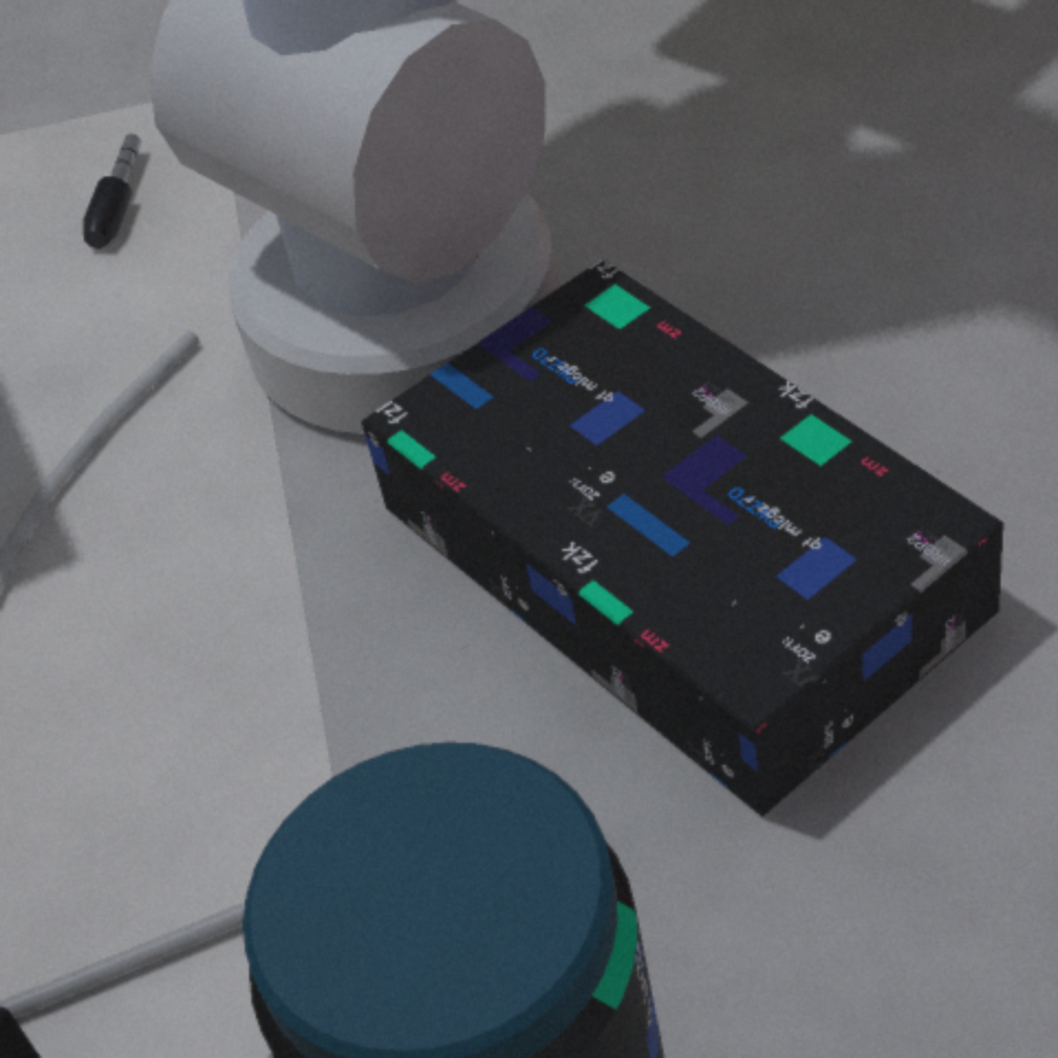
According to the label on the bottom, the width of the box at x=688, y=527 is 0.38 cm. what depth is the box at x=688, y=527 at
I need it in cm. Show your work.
0.38 cm can't be right, so I'll go by the picture.
Physical size ≈ 10.5 cm
Edge pixels: (565, 655), (790, 381)
Size in pixels = sqrt((790 - 565)^2 + (655 - 381)^2) = 355 px
Focal length ≈ 2030 px
Distance = focal length * physical size / size in pixels = 2030 * 10.5 / 355 = 60.0 cm
